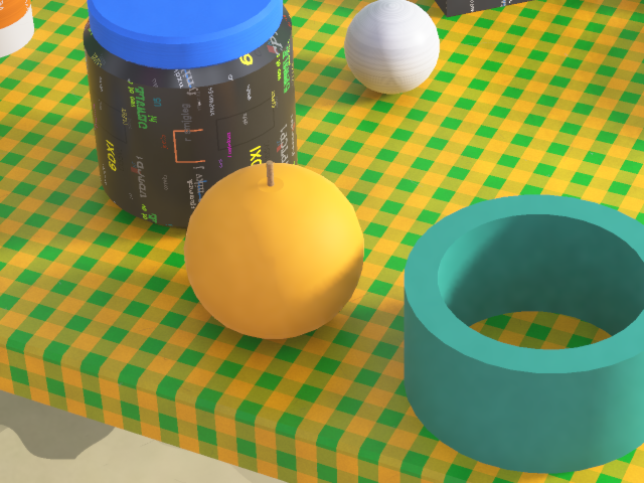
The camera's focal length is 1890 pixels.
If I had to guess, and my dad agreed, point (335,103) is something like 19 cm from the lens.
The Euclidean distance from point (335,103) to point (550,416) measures 25 cm.
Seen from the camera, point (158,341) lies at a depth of 73 cm.
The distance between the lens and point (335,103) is 85 cm.
